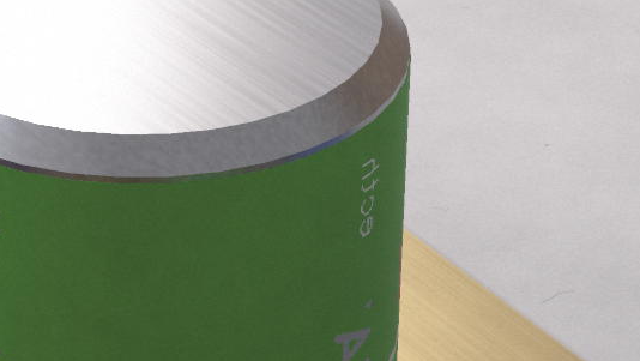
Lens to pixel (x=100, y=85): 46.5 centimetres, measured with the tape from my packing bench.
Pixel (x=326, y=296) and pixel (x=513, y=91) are 26.3 centimetres apart.
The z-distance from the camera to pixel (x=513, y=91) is 73.2 centimetres.
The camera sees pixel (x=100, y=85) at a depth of 46.5 centimetres.
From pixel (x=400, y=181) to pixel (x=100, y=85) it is 5.4 centimetres.
